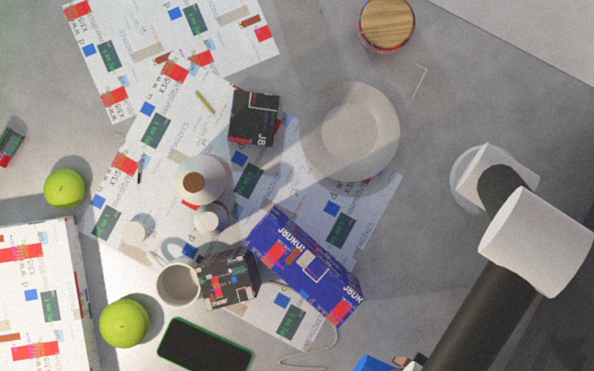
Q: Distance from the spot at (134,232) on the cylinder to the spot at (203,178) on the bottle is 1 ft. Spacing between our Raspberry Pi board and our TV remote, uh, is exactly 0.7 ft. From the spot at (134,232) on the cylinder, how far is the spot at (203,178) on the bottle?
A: 1 ft
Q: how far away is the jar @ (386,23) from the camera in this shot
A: 7 ft
